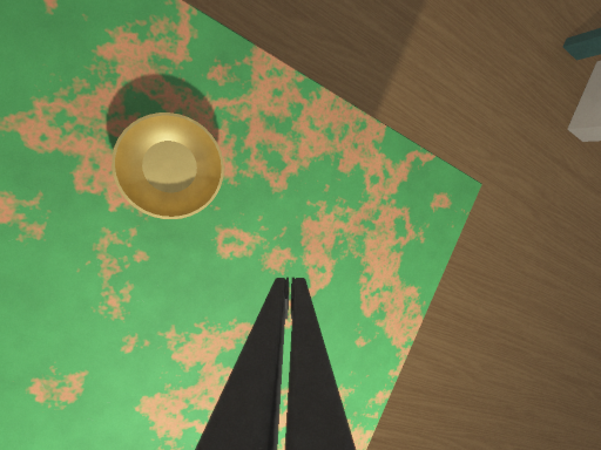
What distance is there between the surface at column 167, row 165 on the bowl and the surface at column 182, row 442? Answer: about 0.361 metres
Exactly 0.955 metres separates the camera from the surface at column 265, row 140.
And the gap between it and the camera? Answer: 0.955 metres
